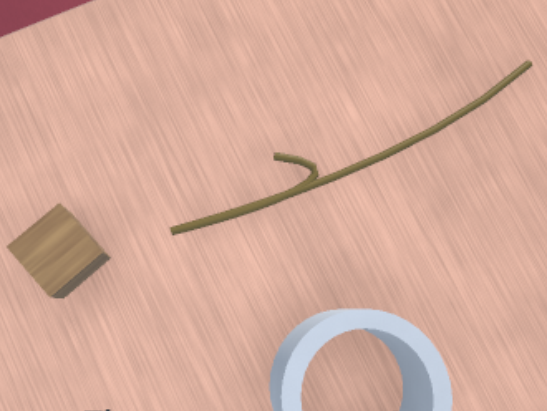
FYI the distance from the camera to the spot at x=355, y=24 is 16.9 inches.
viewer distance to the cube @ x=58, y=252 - 13.2 inches
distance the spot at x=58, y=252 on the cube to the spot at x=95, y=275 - 1.7 inches
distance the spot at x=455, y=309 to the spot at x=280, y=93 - 7.3 inches
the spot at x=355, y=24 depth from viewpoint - 16.9 inches
